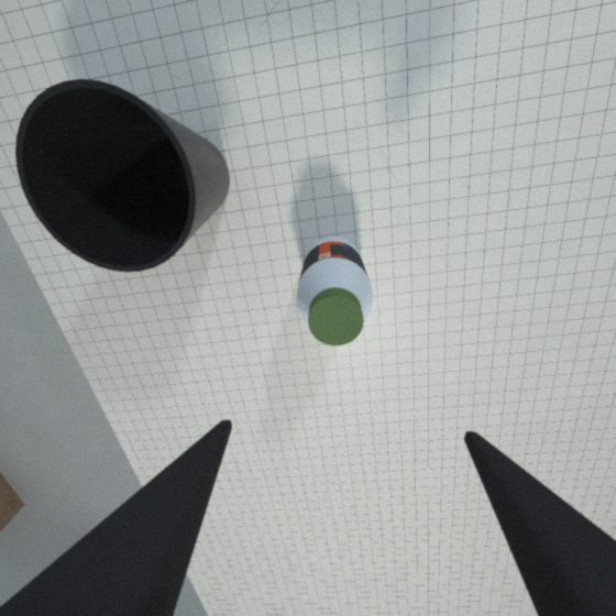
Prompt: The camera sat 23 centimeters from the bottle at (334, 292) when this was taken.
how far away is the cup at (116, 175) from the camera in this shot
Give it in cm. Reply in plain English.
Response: The depth of the cup at (116, 175) is 27 centimeters.

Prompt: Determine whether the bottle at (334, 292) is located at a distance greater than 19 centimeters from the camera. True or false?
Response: True.

